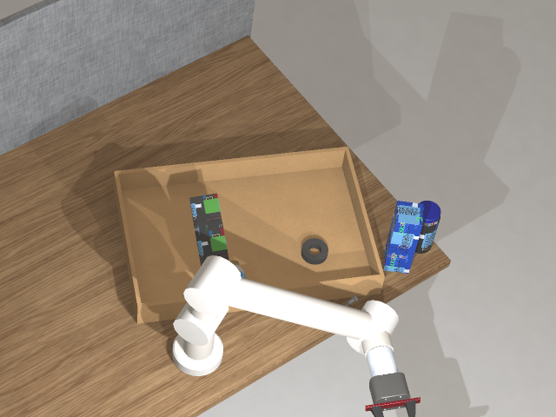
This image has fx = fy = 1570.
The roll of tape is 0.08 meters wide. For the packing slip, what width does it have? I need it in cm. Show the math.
Physical size = 8.0 cm (your figure)
Answer: 8.0 cm
